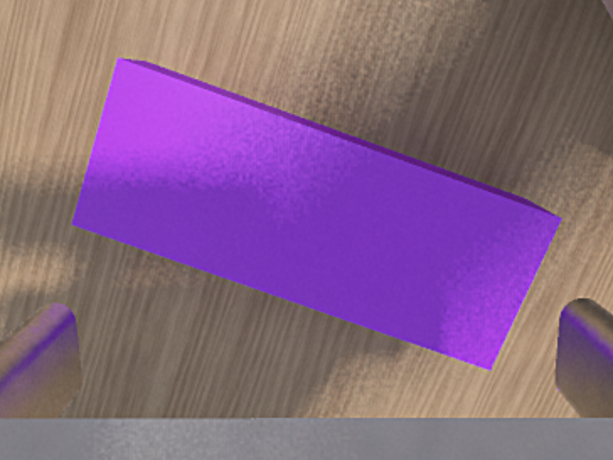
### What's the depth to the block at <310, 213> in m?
0.202

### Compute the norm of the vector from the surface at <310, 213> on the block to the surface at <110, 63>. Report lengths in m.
0.094

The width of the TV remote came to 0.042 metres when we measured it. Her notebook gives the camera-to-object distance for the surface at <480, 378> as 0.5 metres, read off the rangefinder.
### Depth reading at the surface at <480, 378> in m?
0.5

